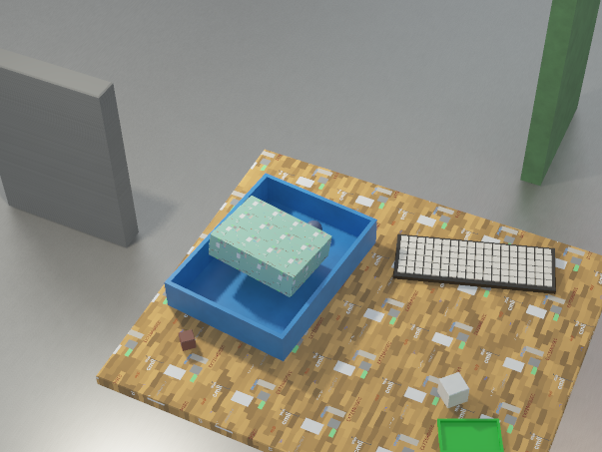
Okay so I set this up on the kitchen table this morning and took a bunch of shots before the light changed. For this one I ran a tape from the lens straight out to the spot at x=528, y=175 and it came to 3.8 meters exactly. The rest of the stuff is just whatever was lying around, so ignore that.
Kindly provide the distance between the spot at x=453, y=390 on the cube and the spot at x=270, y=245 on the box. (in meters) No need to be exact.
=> approx. 0.5 meters
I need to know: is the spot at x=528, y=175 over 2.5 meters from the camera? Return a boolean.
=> true
